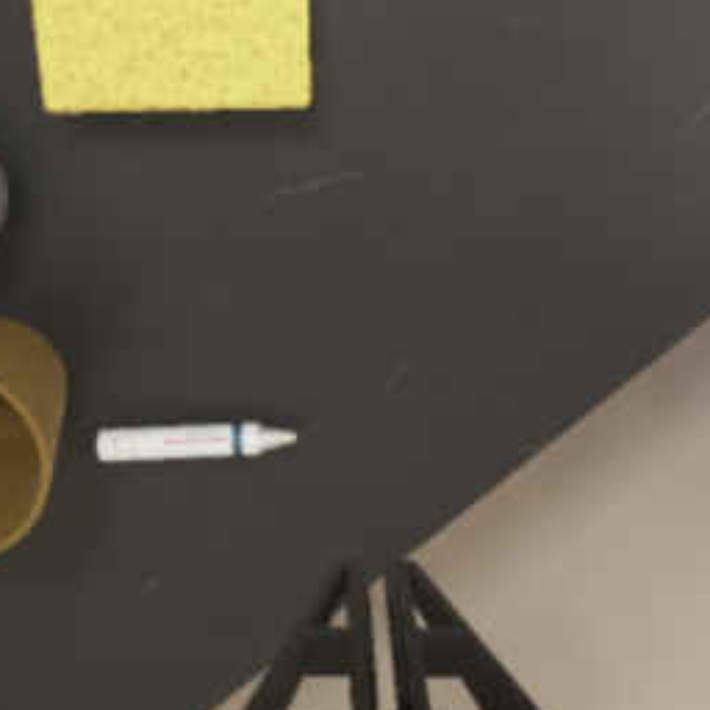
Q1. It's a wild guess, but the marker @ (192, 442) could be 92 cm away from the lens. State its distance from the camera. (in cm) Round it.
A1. about 43 cm

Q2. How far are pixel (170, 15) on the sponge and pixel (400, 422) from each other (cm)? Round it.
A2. about 21 cm

